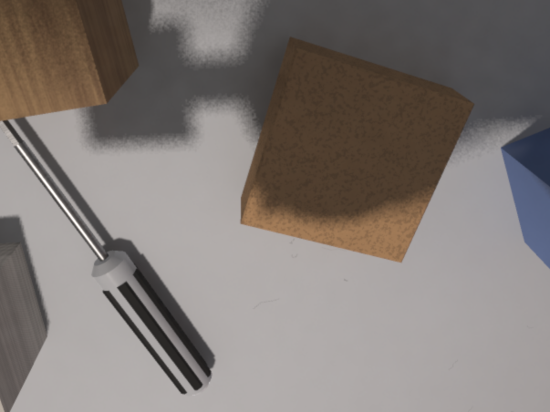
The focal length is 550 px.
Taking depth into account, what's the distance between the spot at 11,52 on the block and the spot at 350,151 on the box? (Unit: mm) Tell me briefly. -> roughly 102 mm
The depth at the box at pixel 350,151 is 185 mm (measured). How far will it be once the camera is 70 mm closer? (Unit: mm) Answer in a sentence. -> That would be 115 mm.
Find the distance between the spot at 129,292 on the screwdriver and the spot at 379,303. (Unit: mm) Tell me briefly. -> Straight line: 107 mm.
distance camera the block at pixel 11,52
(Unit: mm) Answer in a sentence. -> That's 141 mm.
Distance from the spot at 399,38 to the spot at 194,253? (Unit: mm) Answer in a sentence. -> I get 115 mm.
